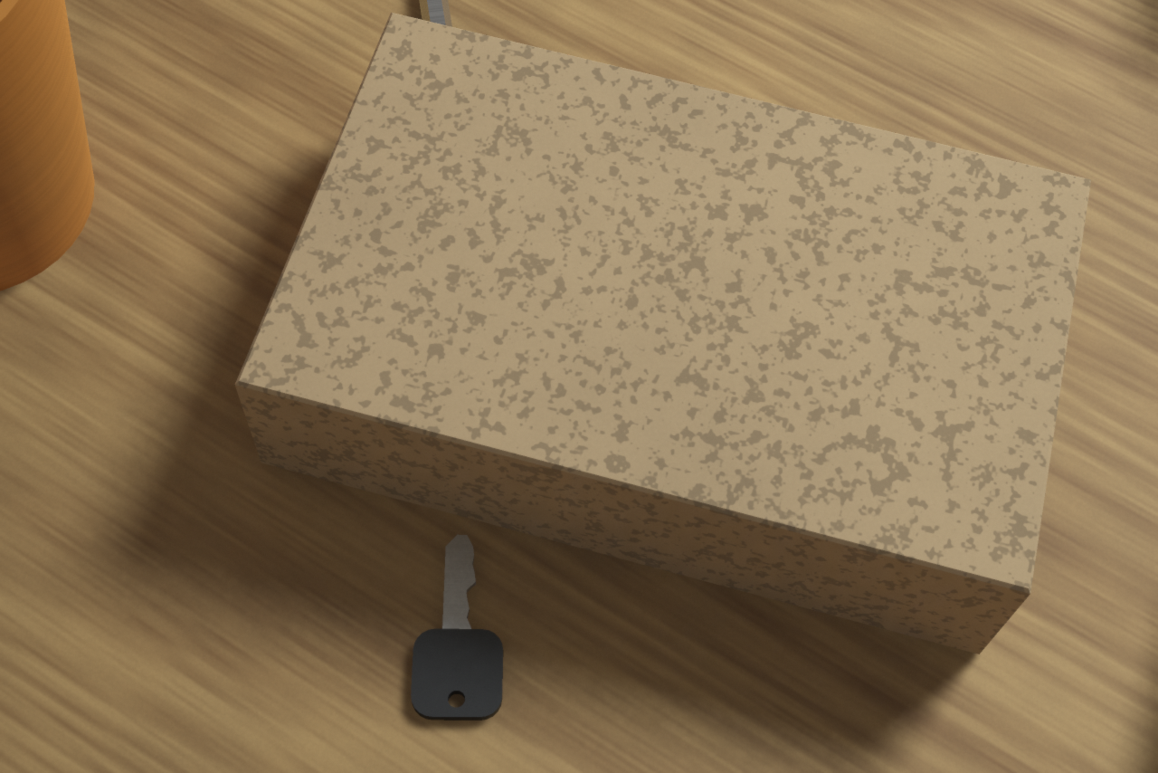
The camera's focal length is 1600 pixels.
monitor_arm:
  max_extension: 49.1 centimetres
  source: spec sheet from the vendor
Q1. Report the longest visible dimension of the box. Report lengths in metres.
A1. 0.179

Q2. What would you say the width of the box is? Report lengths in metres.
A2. 0.118

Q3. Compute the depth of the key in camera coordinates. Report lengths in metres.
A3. 0.371

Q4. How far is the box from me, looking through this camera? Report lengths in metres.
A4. 0.366

